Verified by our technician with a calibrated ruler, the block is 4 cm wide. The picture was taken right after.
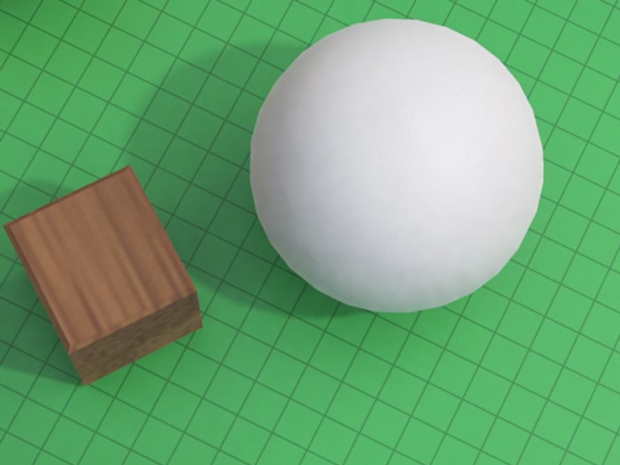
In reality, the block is 4 cm wide.
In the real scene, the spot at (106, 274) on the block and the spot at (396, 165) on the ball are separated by 9 cm, point to point.
